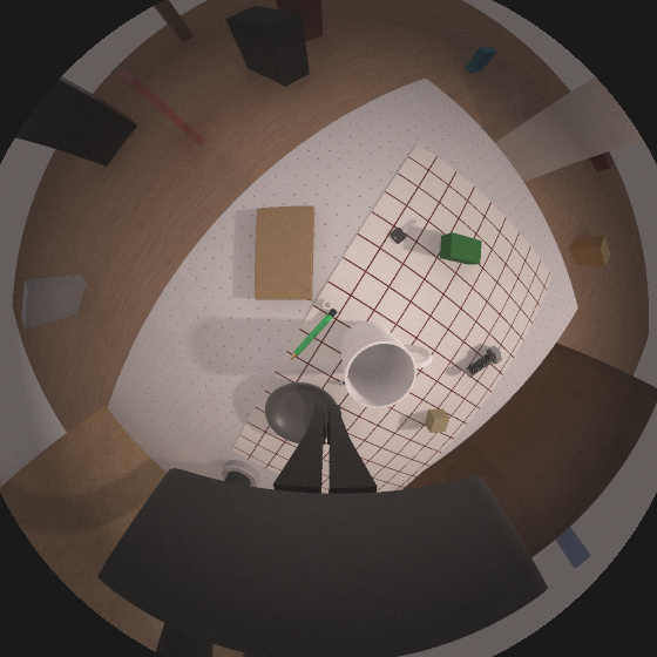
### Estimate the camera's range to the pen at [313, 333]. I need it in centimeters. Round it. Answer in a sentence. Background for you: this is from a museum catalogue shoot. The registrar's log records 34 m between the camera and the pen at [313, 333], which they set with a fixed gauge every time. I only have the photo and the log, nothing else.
About 34 centimeters, going by the photo. Is 34 m a typo?

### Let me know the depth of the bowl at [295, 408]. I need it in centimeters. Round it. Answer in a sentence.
That's 38 centimeters.

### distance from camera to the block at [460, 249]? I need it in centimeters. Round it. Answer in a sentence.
It's 28 centimeters away.

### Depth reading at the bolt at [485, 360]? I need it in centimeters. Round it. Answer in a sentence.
It's about 33 centimeters away.

